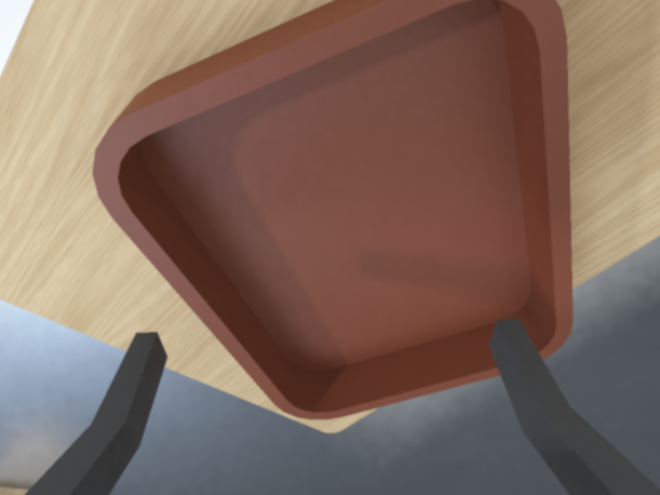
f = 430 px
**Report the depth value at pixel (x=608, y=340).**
24.4 centimeters

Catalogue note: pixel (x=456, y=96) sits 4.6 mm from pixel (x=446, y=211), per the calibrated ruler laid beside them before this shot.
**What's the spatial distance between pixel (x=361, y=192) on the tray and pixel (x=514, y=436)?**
24.1 centimeters

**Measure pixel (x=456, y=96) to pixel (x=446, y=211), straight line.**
It looks closer to 4.6 centimeters, so I'd double-check that 4.6 mm.

